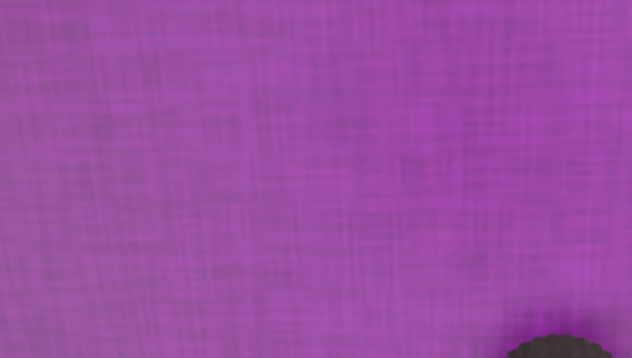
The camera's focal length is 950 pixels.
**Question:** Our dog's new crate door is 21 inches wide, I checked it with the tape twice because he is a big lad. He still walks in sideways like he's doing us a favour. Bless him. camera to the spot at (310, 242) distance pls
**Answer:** 10.7 inches

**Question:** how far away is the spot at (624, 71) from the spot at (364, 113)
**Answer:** 2.7 inches

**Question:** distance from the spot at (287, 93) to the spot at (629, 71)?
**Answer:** 3.6 inches

